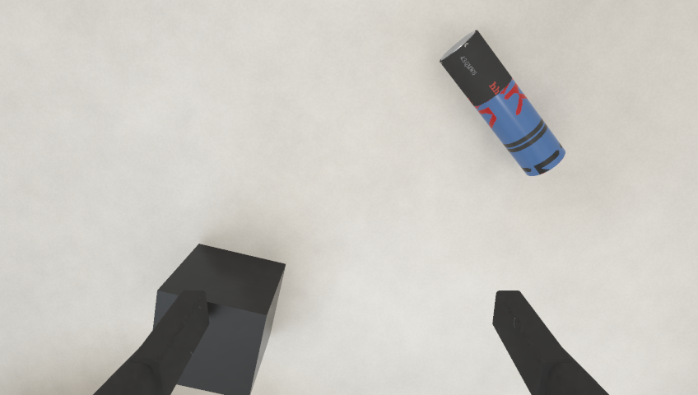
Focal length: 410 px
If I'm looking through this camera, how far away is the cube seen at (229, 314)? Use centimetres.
13.1

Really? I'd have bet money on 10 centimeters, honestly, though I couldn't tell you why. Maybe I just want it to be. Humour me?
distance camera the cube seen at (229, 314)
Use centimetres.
13.1

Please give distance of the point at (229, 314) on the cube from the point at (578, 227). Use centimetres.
12.9

